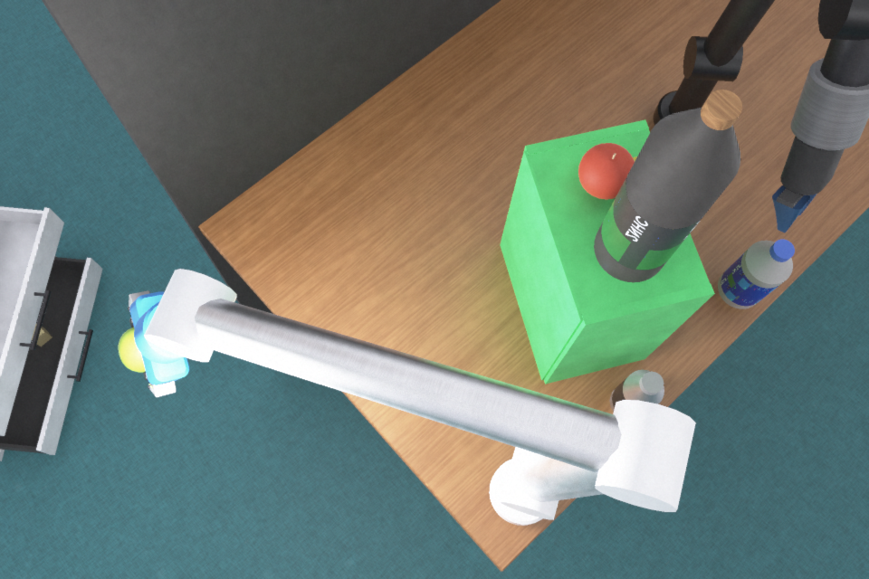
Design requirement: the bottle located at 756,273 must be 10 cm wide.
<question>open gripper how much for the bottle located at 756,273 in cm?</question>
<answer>About 6.7 cm.</answer>
